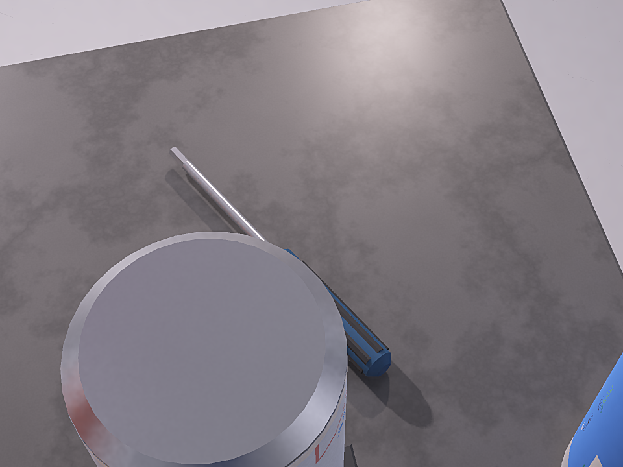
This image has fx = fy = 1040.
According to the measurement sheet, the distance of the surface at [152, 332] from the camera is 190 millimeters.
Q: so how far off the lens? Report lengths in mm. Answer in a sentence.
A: The surface at [152, 332] has a depth from the camera of 190 millimeters.
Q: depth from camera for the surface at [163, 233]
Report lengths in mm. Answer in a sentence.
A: Measured from the camera, the surface at [163, 233] is 435 millimeters away.
